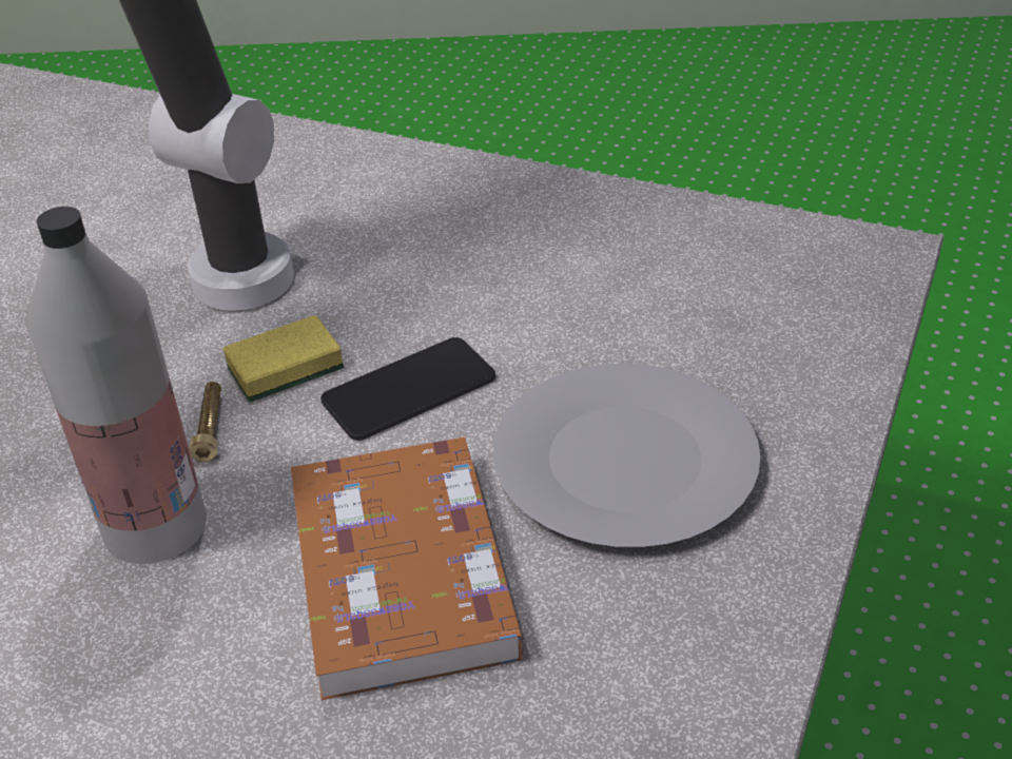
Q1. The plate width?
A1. roughly 9.2 inches

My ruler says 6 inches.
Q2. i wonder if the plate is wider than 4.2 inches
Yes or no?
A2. yes

